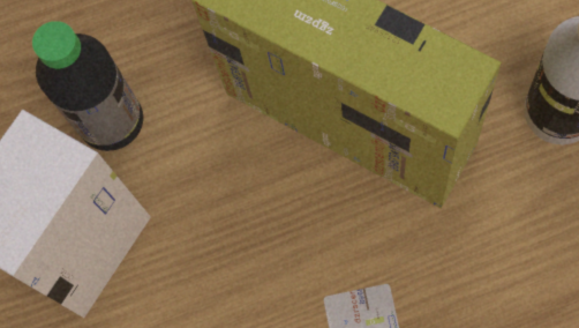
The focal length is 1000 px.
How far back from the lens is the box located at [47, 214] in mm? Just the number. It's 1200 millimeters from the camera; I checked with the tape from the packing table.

1200

